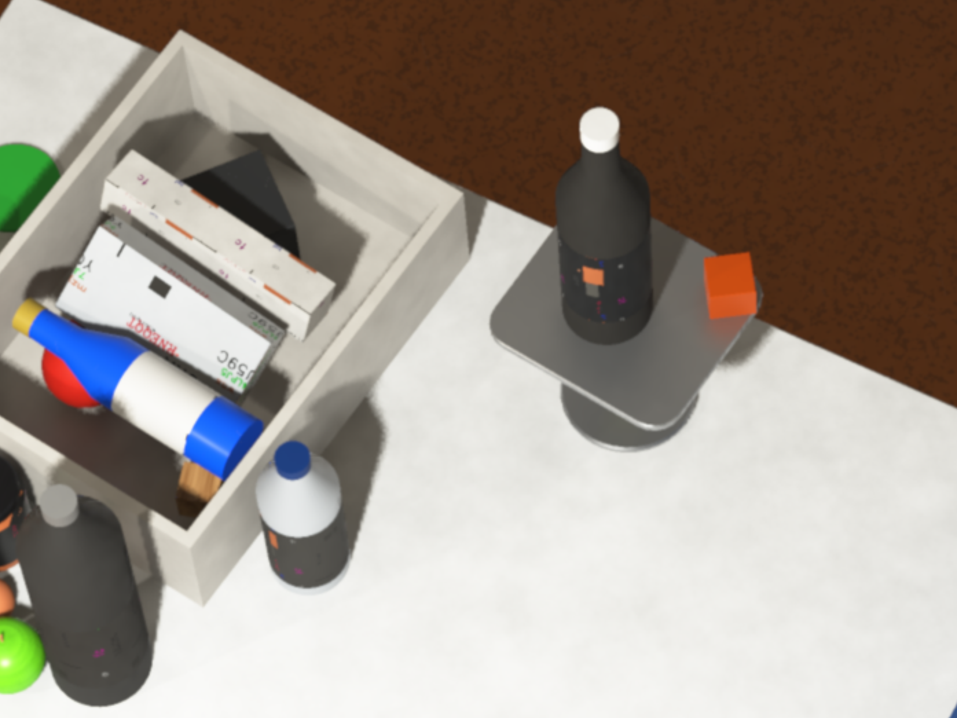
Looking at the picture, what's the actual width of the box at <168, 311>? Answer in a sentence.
I'd say 0.08 metres.
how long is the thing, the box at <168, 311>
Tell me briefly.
Somewhere around 0.18 metres.
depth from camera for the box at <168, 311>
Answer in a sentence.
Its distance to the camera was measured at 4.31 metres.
You said it's 4.31 metres.
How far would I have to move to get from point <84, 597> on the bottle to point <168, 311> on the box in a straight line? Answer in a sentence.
It comes to 0.33 metres.
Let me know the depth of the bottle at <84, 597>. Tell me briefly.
4.09 metres.
